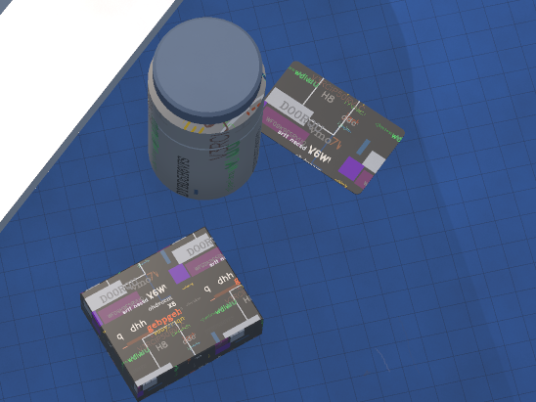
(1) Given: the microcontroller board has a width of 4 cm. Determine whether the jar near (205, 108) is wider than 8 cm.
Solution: no
